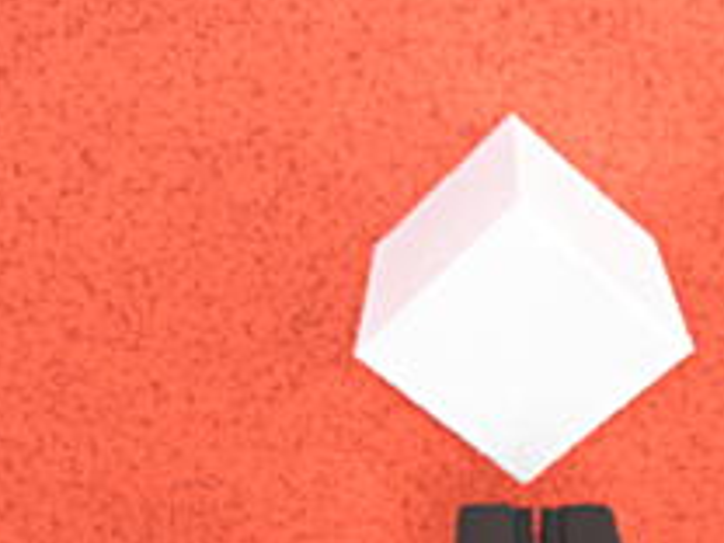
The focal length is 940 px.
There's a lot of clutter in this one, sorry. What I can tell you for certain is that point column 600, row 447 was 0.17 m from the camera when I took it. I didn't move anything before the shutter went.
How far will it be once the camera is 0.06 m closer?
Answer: 0.11 m
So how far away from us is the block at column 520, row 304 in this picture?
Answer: approx. 0.12 m
